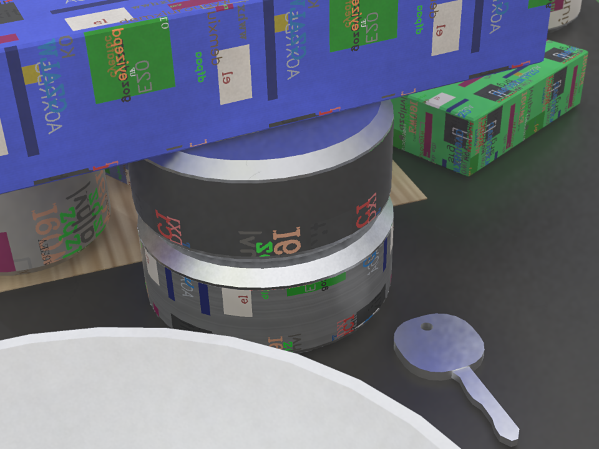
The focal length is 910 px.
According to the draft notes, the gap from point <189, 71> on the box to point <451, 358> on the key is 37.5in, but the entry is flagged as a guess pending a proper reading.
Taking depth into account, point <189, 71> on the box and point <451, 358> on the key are 4.7in apart.
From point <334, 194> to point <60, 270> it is 4.8in.
